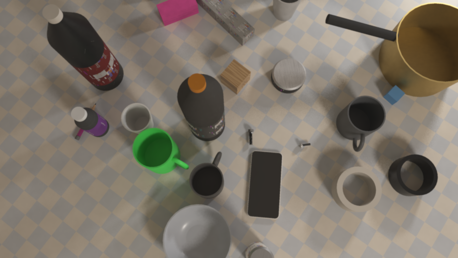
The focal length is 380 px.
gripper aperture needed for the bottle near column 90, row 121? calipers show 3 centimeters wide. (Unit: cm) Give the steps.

Real span = 3.0 cm (your figure)
No estimate is needed, so the answer is 3.0 cm.
